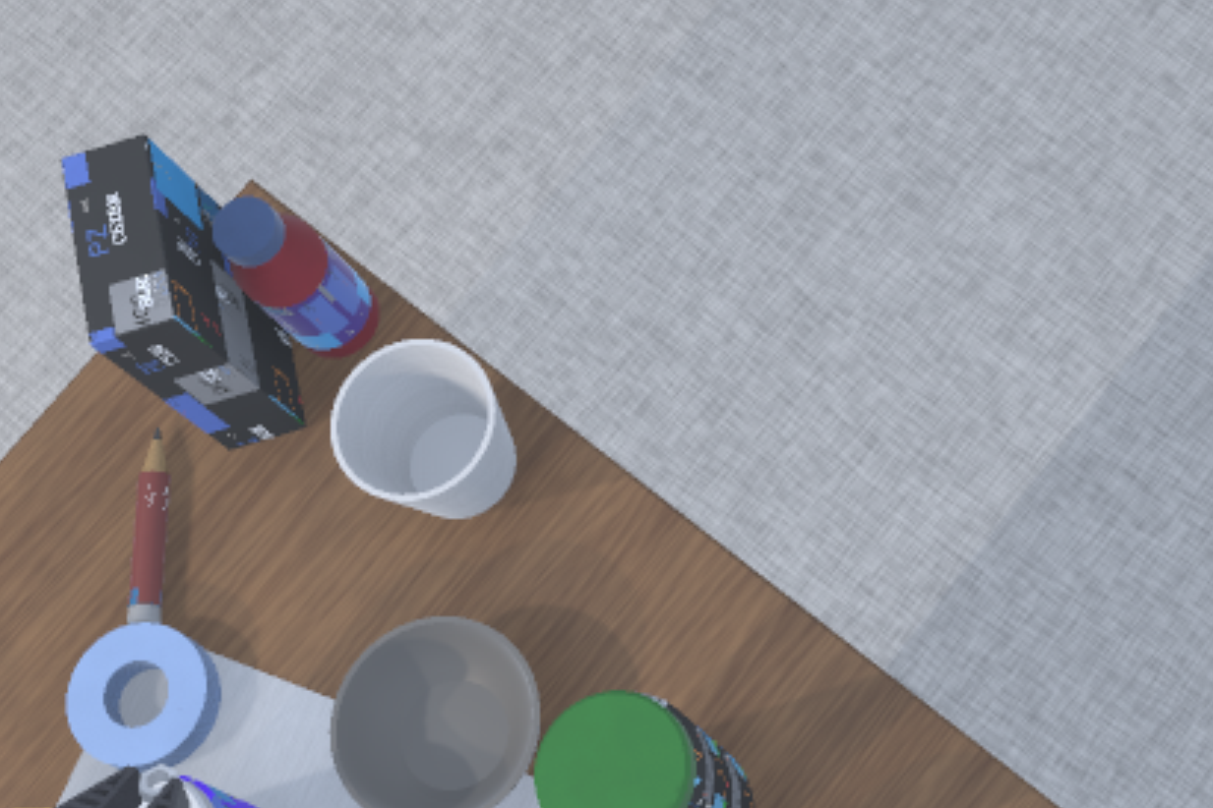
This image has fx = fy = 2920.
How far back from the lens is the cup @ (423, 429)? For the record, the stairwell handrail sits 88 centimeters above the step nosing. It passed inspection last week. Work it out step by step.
Real size ≈ 8.8 cm
Edge pixels: (336, 396), (514, 451)
Apparent size = √((514 − 336)² + (451 − 396)²) = 186 px
Distance from the camera = focal length × real size / apparent size = 2920 × 8.8 / 186 = 138.2 cm
